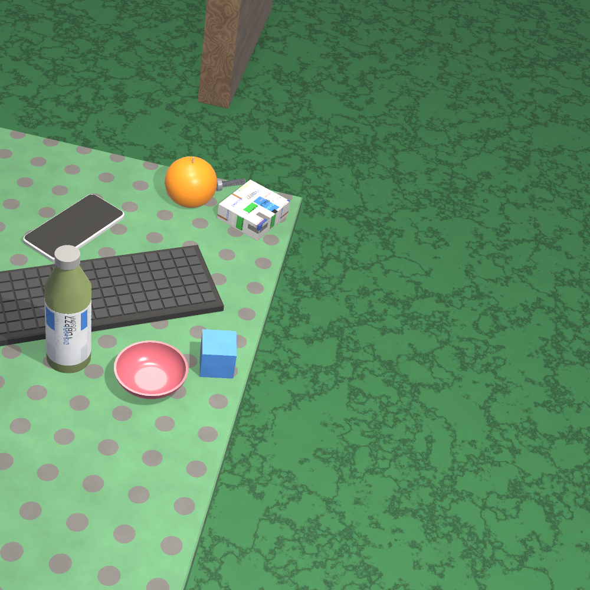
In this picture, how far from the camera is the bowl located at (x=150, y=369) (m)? Depth: 1.37 metres.
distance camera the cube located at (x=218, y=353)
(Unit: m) 1.35 metres.
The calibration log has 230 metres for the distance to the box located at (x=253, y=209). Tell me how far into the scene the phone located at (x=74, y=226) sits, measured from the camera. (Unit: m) Depth: 1.54 metres.
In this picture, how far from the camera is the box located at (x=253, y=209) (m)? Roughly 1.59 metres. The 230 metres figure must have the wrong number or unit.
